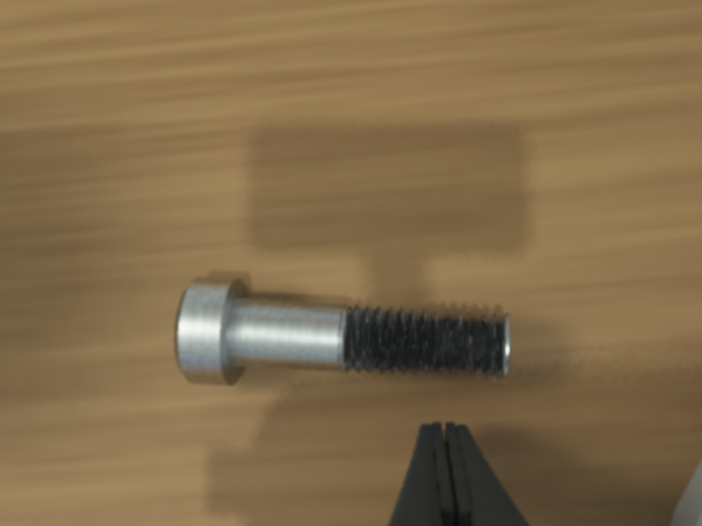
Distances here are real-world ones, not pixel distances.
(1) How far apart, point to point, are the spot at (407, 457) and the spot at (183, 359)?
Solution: About 5.6 centimeters.
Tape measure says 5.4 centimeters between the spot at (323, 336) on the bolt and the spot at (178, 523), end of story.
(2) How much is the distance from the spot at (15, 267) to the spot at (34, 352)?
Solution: Straight line: 2.1 centimeters.
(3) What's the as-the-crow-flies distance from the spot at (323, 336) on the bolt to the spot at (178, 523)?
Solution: It's 5.4 centimeters.
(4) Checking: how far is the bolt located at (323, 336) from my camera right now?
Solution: The camera is 16 centimeters from the bolt located at (323, 336).
